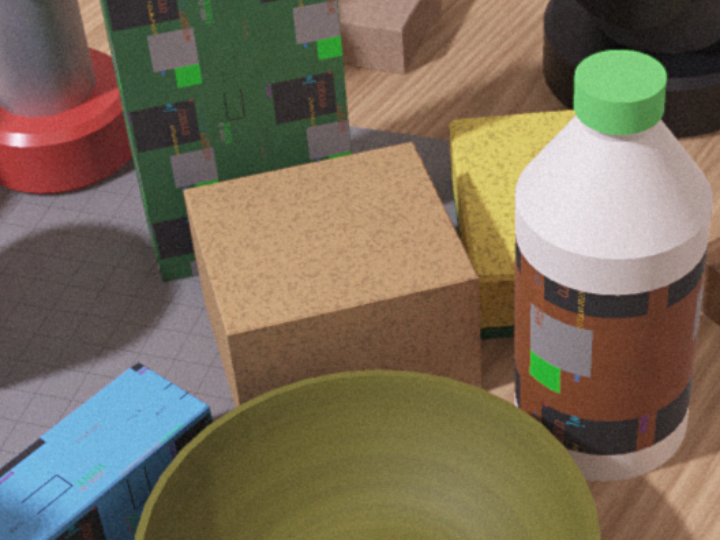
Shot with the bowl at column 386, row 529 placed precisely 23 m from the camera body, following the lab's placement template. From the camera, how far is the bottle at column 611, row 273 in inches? approx. 20.7 inches
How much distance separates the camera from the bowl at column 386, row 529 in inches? It looks closer to 22.8 inches, so I'd double-check that 23 m.
